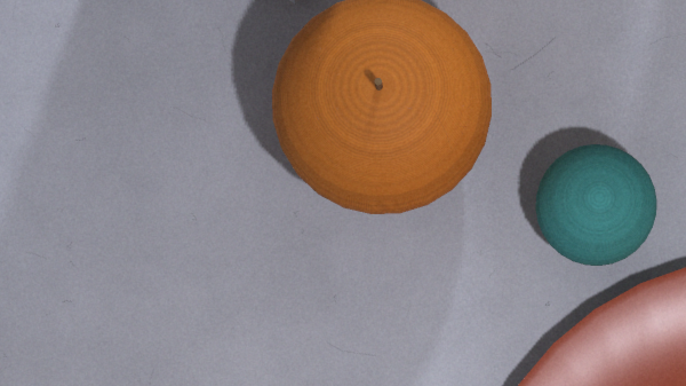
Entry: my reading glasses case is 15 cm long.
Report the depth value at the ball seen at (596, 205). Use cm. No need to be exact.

Approximately 87 cm.

